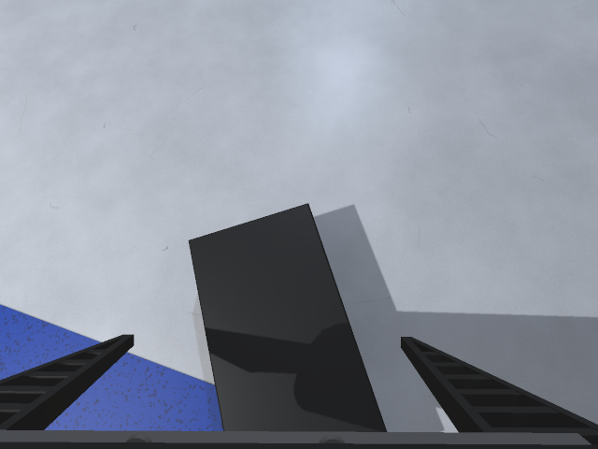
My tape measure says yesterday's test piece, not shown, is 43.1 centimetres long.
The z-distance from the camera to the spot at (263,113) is 22.8 centimetres.
